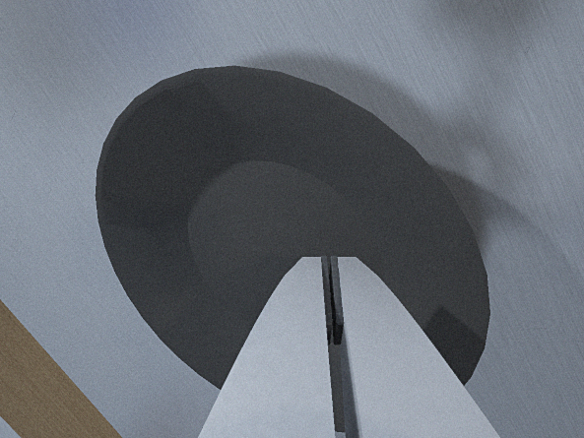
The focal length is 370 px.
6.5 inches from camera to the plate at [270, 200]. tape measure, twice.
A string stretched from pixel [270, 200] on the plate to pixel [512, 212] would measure 3.7 inches.
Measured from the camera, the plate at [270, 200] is 6.5 inches away.
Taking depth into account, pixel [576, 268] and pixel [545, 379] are 2.2 inches apart.
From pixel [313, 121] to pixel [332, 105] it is 0.5 inches.
